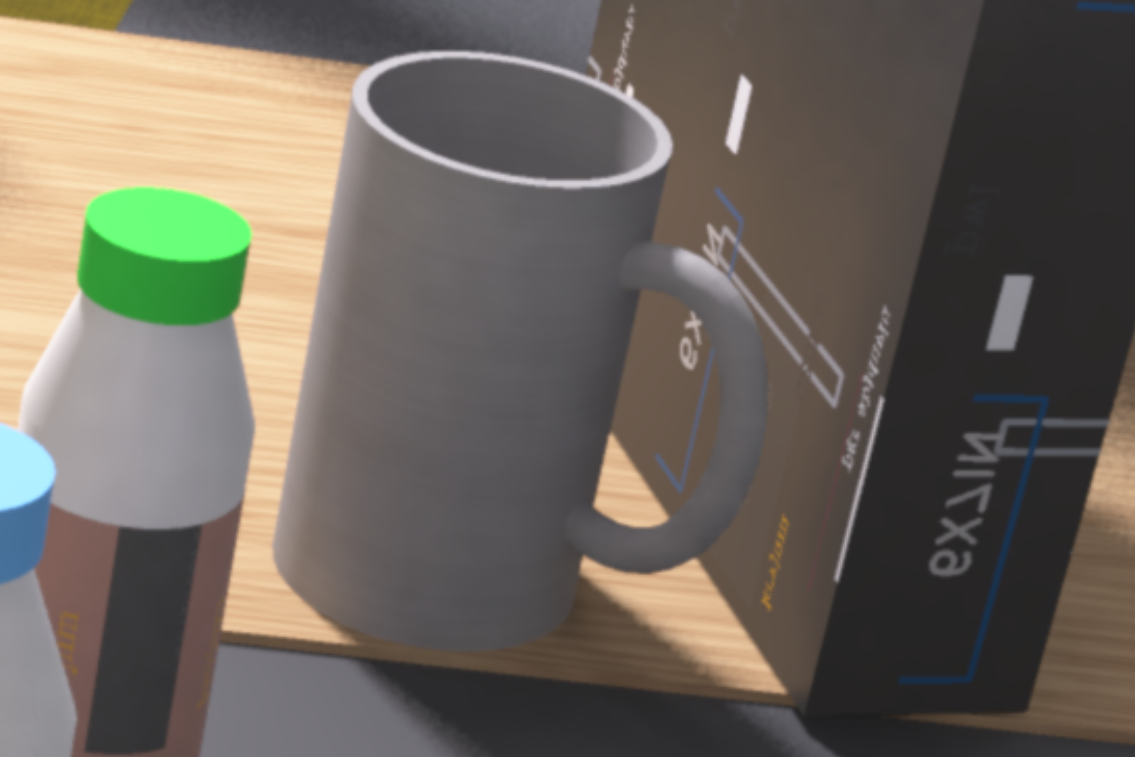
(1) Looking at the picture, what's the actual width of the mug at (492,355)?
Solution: 3.8 inches
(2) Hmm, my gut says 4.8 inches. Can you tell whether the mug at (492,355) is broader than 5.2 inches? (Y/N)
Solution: N
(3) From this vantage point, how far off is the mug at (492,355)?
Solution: 31.1 inches
